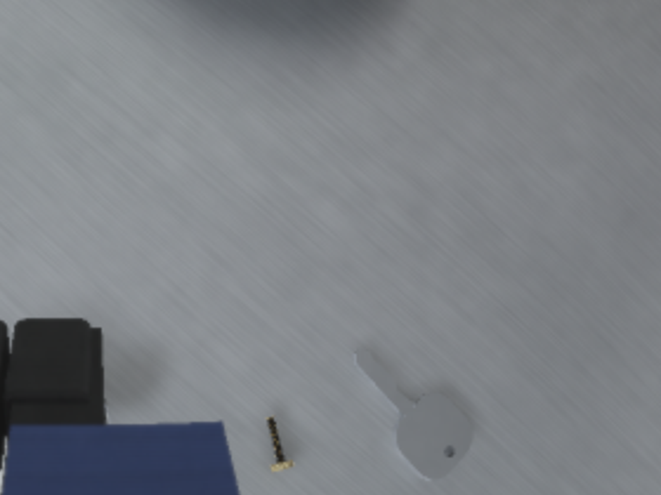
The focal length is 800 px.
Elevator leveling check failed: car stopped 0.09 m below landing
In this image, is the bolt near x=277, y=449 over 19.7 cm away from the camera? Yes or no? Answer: Yes
